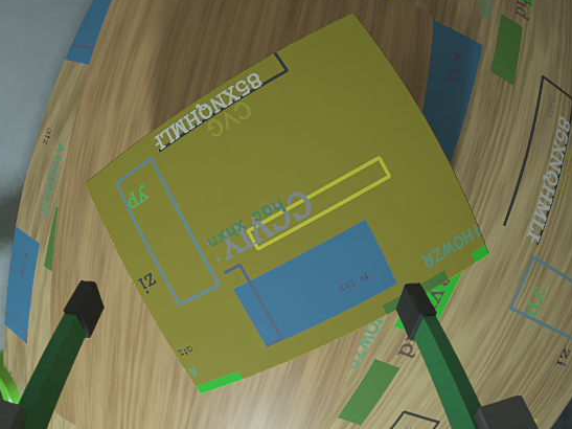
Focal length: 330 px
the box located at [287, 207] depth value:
16 centimeters.
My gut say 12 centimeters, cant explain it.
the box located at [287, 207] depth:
16 centimeters.
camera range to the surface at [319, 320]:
16.1 centimeters.
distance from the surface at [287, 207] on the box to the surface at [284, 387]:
17.7 centimeters.
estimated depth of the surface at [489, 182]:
23.1 centimeters.
